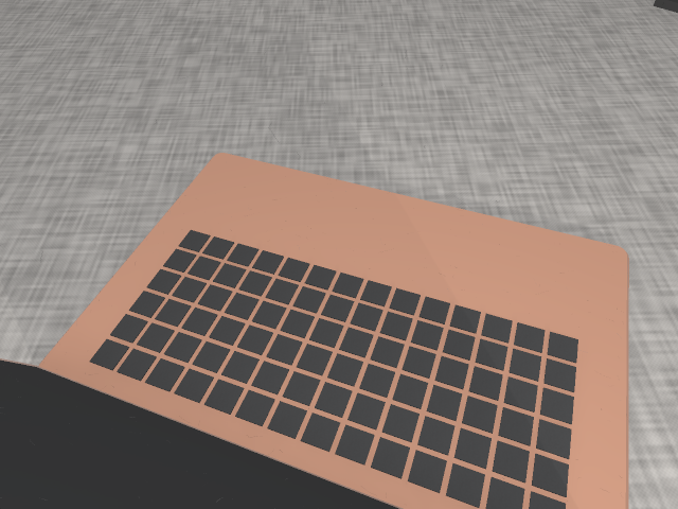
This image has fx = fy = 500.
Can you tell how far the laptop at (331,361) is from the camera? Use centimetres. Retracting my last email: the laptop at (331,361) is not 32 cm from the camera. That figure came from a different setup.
29.1
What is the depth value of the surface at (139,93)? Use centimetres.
49.9
